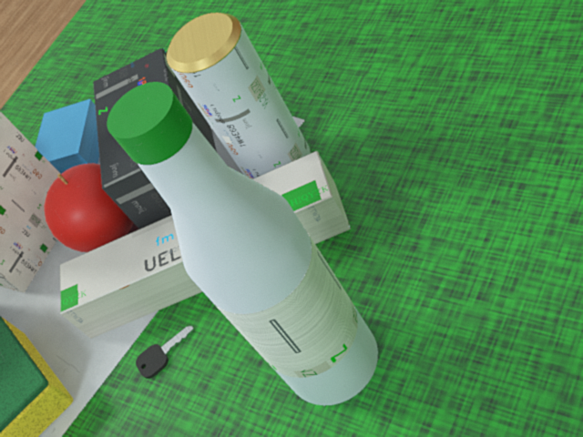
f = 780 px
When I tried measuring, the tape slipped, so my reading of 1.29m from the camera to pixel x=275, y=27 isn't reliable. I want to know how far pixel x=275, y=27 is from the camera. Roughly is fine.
0.7m
